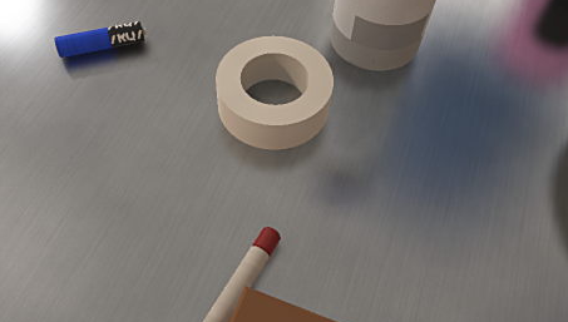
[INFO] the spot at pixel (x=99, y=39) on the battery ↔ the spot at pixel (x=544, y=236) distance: 23 cm.
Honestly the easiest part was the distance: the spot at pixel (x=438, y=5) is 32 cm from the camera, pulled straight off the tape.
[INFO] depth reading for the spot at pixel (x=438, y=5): 32 cm.
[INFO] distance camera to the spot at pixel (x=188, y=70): 28.4 cm.
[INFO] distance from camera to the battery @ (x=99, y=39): 28.1 cm.
